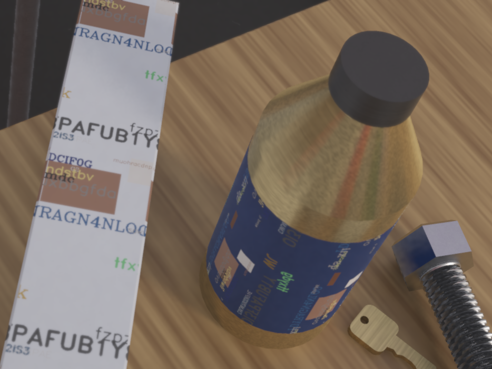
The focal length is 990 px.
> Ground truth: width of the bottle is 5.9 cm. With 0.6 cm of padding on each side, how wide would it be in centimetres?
7.1 cm
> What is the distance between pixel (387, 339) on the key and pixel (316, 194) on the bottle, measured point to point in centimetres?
12 cm
